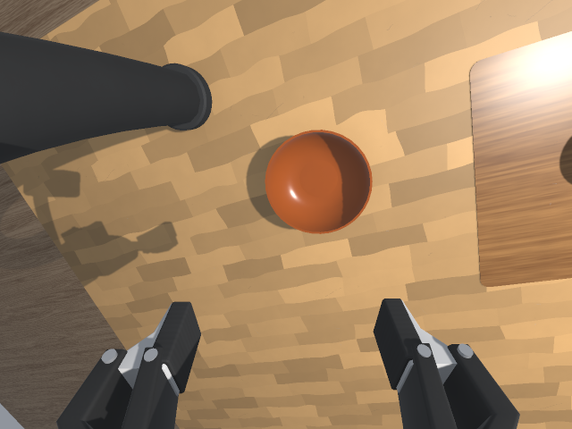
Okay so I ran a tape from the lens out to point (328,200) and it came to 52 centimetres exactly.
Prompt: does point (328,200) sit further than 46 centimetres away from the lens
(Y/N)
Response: Y

